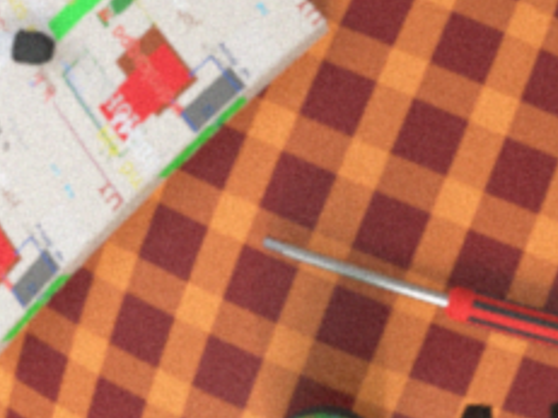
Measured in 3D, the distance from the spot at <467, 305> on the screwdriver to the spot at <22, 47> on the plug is 0.237 m.
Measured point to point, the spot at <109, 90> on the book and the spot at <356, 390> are 0.177 m apart.
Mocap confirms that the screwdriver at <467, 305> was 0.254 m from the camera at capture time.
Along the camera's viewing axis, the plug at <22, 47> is 0.279 m out.
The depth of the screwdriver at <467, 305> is 0.254 m.
